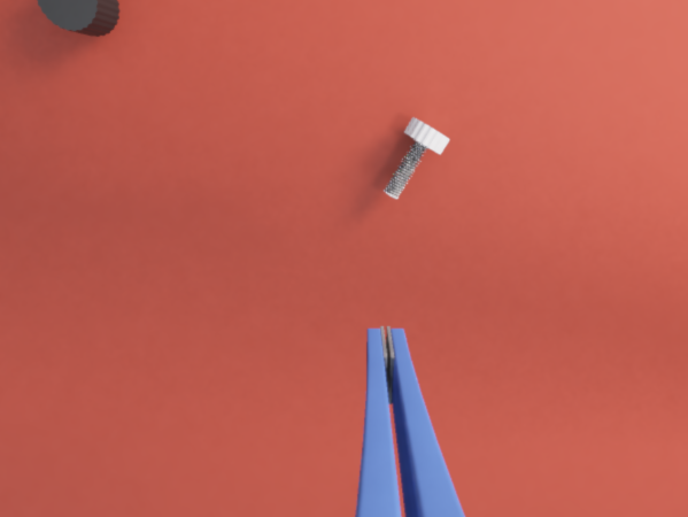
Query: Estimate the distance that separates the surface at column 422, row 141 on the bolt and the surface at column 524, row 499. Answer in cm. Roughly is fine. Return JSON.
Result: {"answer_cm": 25}
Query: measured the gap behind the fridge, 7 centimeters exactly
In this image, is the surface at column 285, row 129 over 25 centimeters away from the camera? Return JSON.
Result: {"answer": false}
